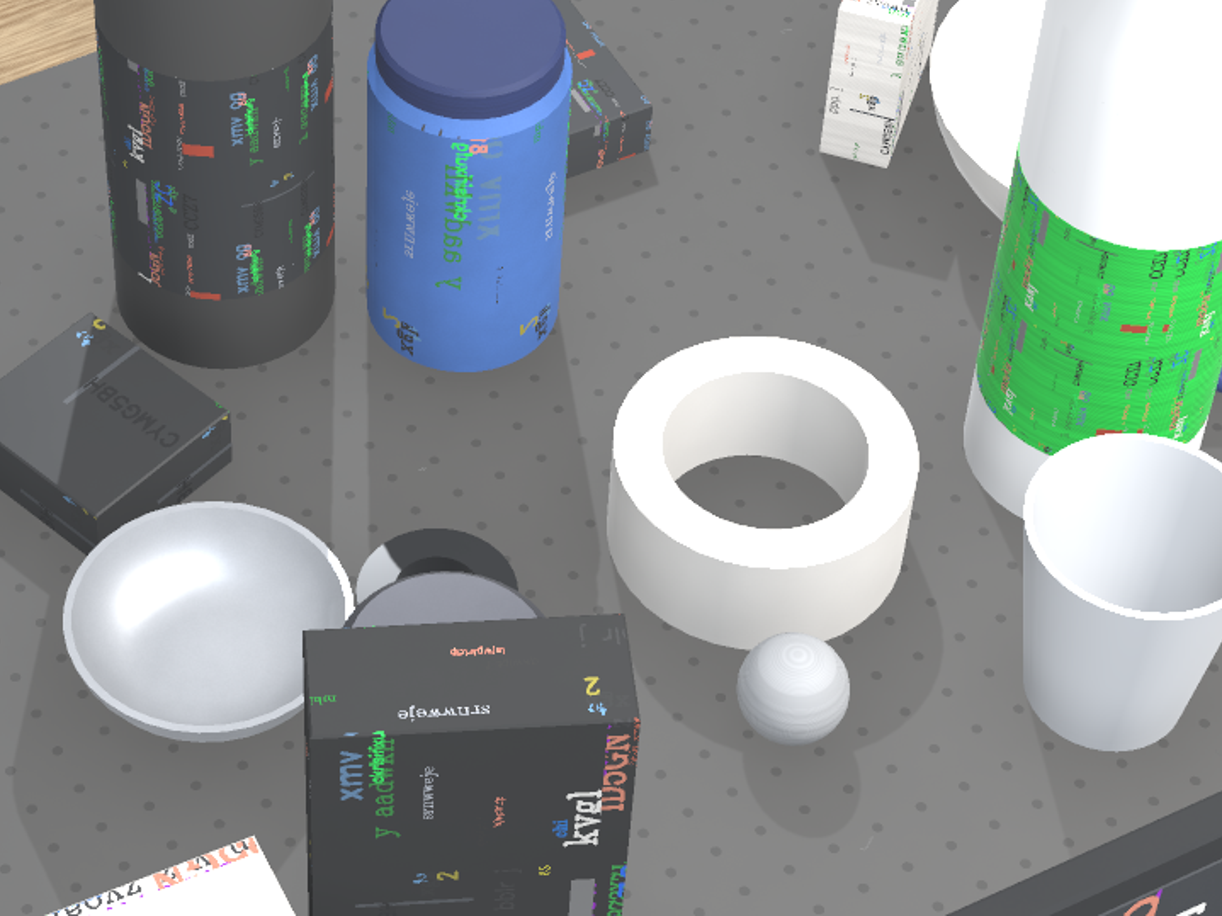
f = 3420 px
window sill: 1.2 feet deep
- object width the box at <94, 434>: 0.3 feet
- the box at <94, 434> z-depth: 4.2 feet
